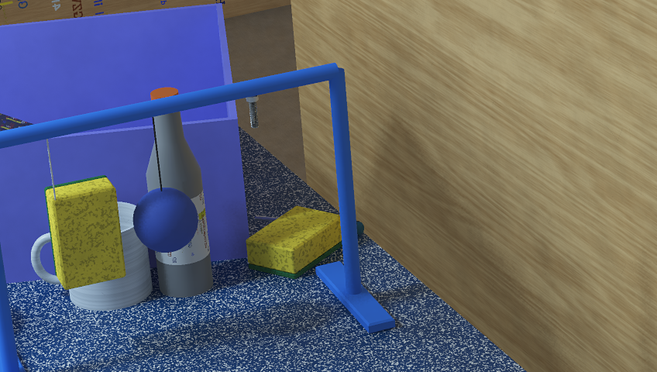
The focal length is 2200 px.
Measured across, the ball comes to 0.07 metres.
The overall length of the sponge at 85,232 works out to 0.11 metres.
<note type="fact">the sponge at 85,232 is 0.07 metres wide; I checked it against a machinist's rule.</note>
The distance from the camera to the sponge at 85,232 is 2.21 metres.
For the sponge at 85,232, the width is 0.07 metres.
